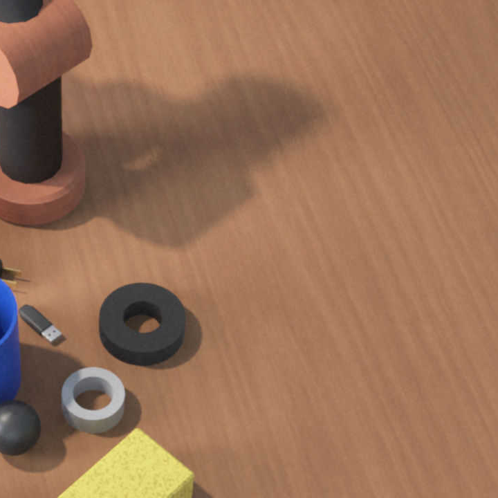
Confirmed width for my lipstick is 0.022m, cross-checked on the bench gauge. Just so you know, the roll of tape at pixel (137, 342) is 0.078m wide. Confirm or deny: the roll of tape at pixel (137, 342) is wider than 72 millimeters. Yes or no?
yes
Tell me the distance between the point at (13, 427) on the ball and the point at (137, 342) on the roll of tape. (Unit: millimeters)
152
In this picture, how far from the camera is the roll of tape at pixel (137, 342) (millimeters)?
1402
